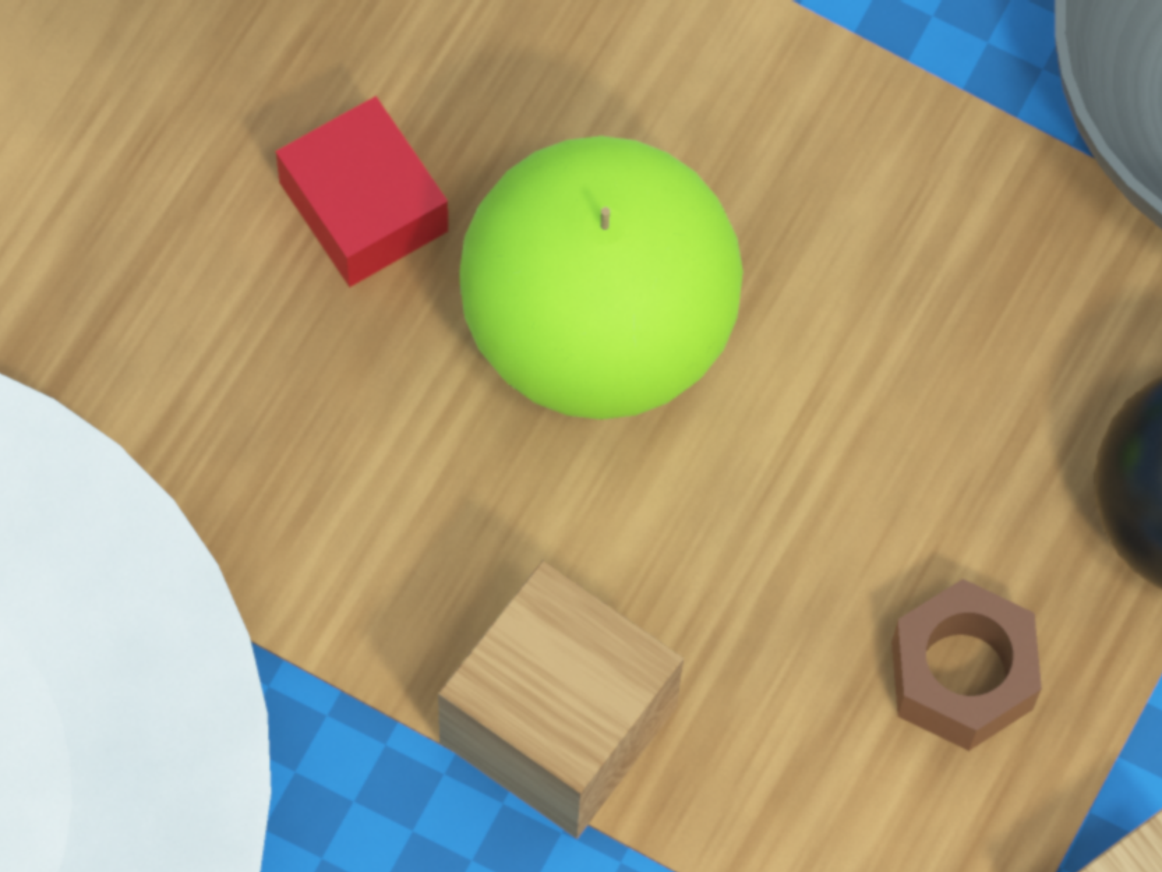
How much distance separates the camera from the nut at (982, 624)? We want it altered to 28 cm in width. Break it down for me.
Real span: about 4.4 cm
Edges: (894, 630), (1036, 698)
Span in pixels = sqrt((1036 - 894)^2 + (698 - 630)^2) = 157 px
Focal length: about 4260 px
Depth = focal length * real span / span in pixels = 4260 * 4.4 / 157 = 119.4 cm
